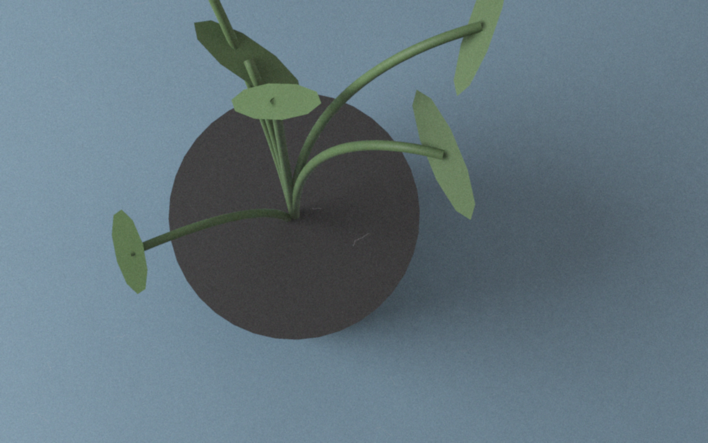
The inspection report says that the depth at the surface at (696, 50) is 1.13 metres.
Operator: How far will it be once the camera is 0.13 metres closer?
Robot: 1 metre
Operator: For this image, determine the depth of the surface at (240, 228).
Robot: ~1.03 metres
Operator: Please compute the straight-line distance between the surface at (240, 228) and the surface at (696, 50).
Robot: ~0.23 metres
